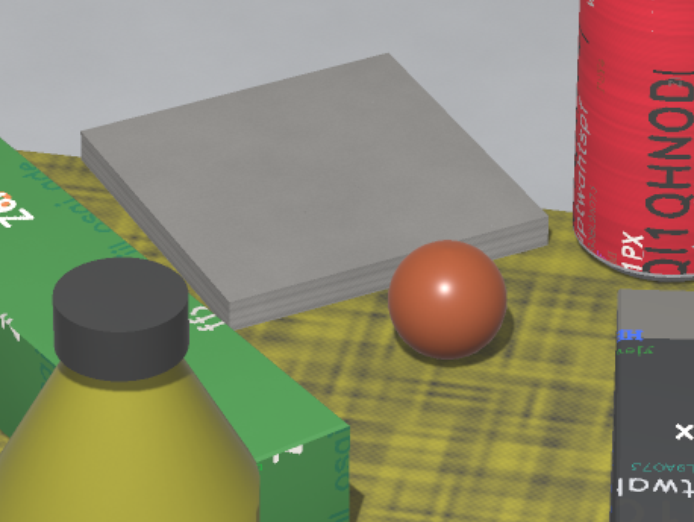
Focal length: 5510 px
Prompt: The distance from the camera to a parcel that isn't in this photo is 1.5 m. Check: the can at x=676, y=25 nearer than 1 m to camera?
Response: no

